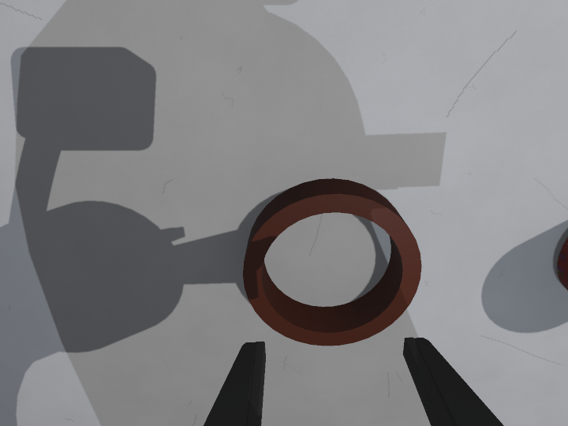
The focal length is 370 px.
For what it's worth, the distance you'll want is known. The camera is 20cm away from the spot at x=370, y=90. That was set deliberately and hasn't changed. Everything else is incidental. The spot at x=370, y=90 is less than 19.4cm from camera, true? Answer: No.
